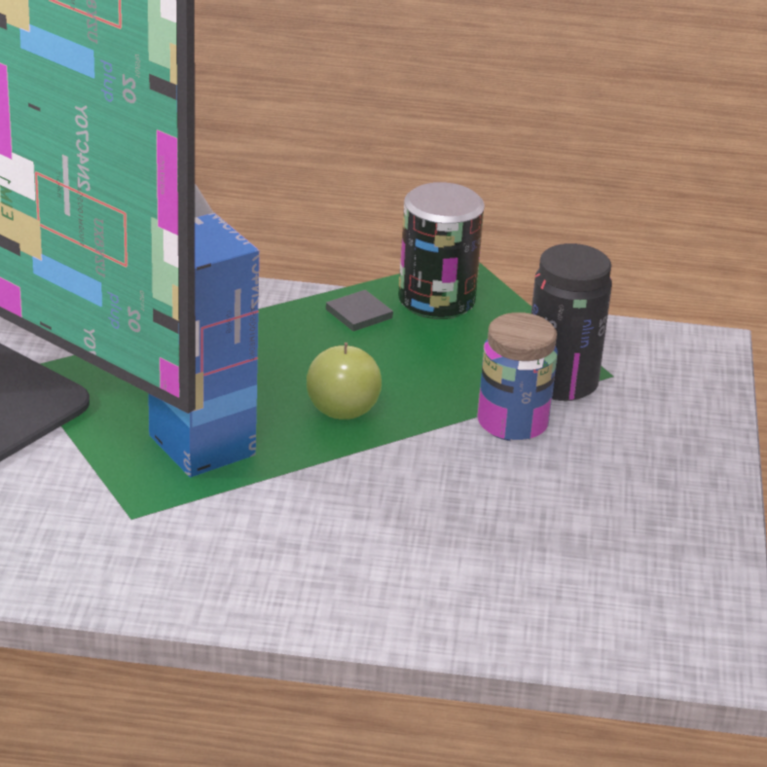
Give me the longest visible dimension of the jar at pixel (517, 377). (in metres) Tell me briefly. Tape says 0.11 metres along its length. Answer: That's given as 0.11 metres.
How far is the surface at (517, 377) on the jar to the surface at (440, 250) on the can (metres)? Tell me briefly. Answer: 0.21 metres
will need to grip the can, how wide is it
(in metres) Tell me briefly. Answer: 0.07 metres wide.
